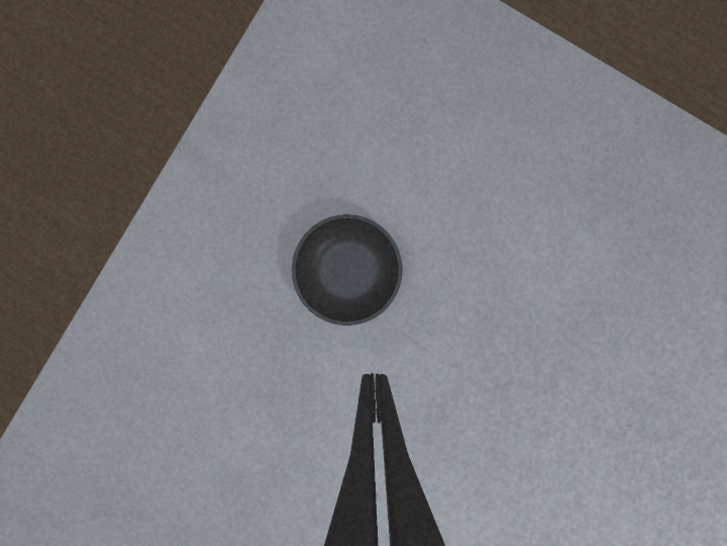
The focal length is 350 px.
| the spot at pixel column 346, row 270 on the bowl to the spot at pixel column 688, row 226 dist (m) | 0.283 |
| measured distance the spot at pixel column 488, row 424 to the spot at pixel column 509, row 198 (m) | 0.187 |
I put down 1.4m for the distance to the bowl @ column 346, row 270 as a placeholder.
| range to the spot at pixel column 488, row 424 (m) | 0.293 |
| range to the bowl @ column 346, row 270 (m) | 0.29 |
